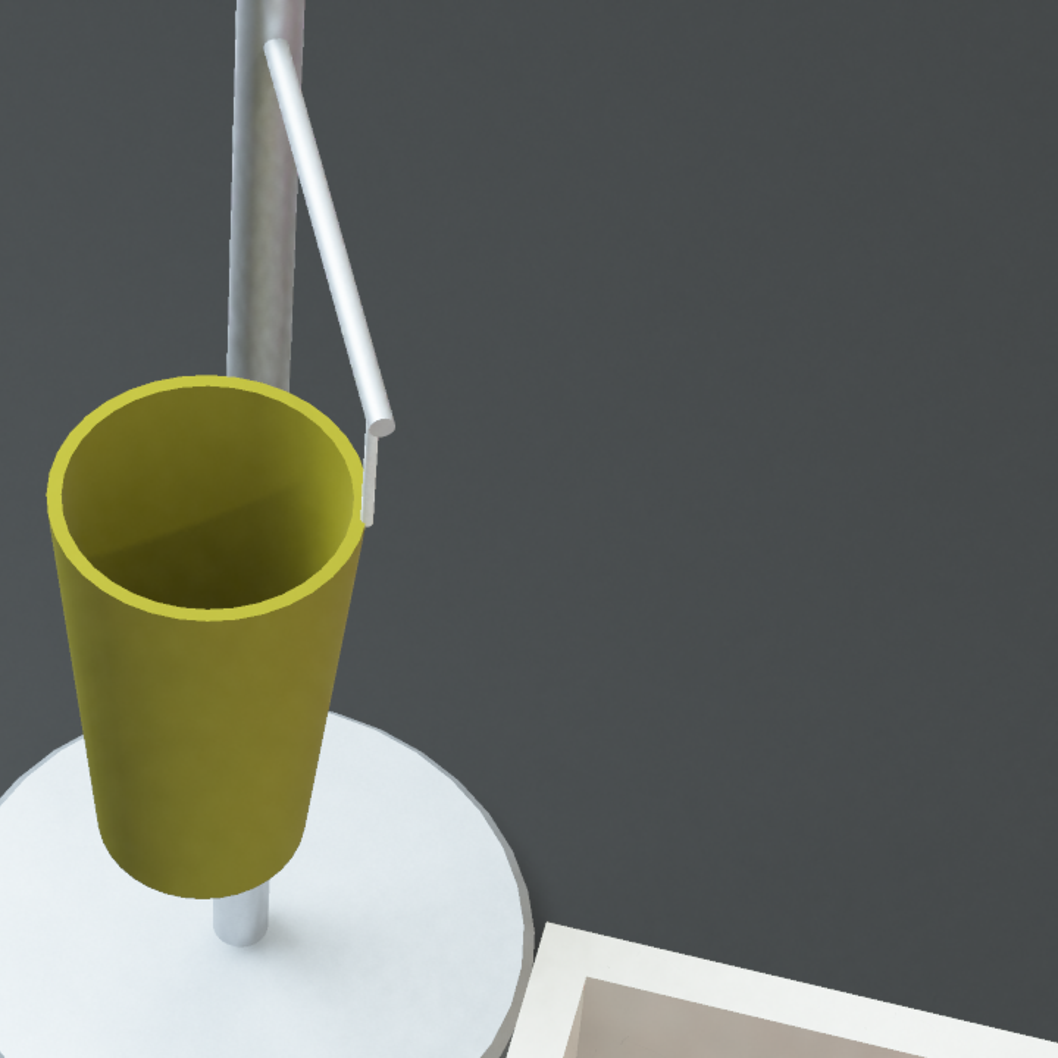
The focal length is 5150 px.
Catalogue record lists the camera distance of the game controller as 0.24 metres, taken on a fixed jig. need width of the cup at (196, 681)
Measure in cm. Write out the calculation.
Depth ≈ 105.4 cm
Opposite edges: (69, 644), (345, 629)
Apparent size = √((345 - 69)² + (644 - 629)²) = 276 px
Actual size = depth × apparent size / focal length = 105.4 × 276 / 5150 = 5.6 cm
